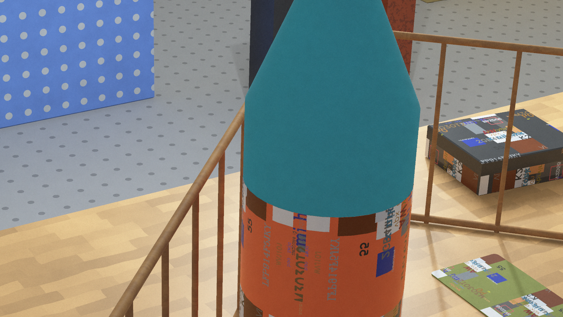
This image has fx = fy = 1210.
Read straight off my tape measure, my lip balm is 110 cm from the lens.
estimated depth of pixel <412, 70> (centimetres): 341.3
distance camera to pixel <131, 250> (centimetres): 77.4
